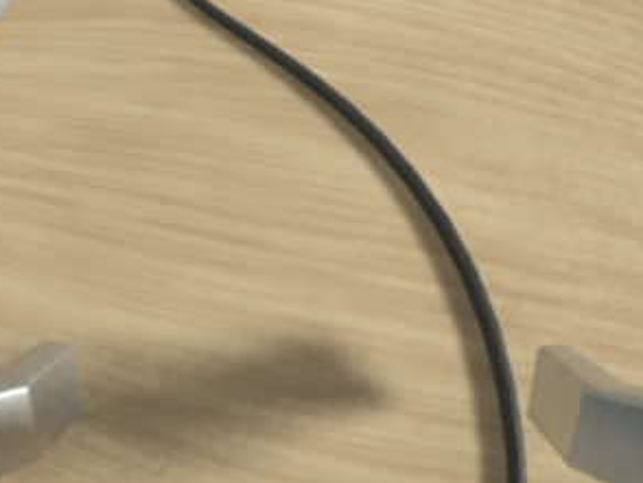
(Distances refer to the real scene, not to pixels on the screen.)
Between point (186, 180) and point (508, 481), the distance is 5 in.
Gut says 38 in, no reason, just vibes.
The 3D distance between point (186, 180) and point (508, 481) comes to 5 in.
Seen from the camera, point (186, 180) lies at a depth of 6 in.
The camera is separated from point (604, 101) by 7 in.
